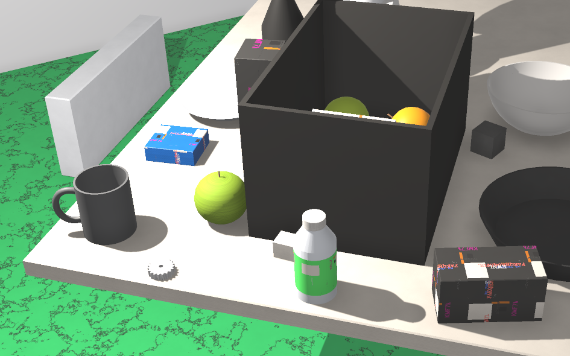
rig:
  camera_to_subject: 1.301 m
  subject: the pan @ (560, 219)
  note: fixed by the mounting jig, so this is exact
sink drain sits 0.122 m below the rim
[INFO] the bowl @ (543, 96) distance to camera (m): 1.587
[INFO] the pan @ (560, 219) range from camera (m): 1.301
